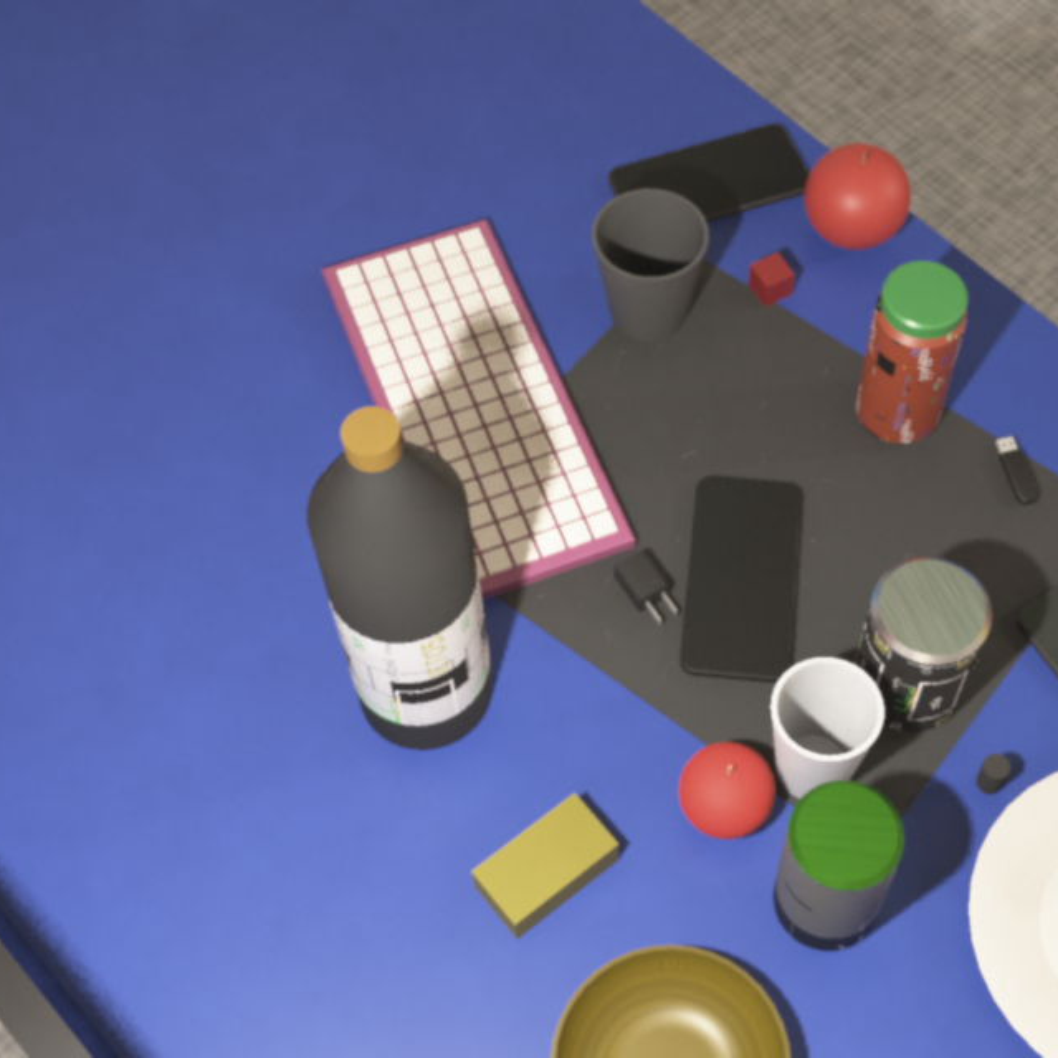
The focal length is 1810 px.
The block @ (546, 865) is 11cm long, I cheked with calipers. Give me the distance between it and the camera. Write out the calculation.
Physical span = 11.0 cm (your figure)
Edge pixels: (491, 908), (599, 823)
Span in the image = sqrt((599 - 491)^2 + (908 - 823)^2) = 137 px
Depth = focal length * physical span / span in the image = 1810 * 11.0 / 137 = 145.3 cm
